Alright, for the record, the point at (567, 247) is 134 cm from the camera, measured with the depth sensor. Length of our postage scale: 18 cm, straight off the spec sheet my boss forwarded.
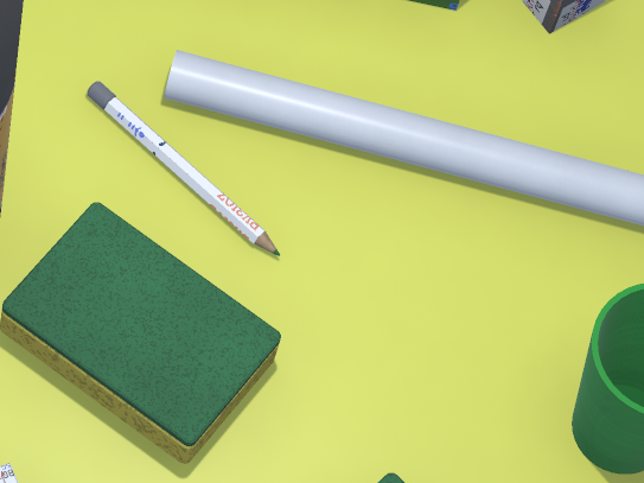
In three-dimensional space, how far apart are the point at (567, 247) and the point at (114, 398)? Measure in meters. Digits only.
0.22
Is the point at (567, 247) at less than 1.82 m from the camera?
Yes.
